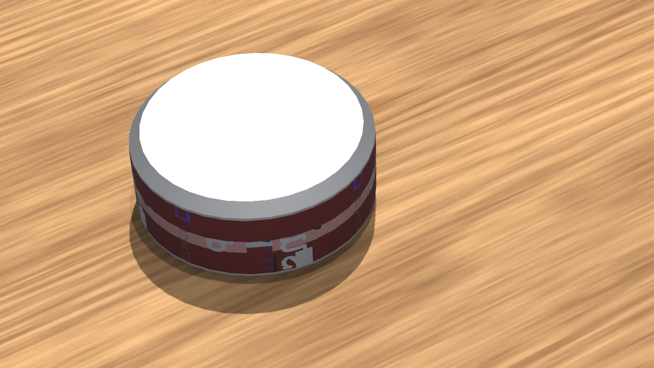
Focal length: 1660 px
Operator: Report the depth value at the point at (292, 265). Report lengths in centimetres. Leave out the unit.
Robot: 55.8
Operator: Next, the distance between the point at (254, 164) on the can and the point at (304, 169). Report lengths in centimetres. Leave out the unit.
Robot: 1.7
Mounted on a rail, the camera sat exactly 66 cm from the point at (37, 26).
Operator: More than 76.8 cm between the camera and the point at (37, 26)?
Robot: no
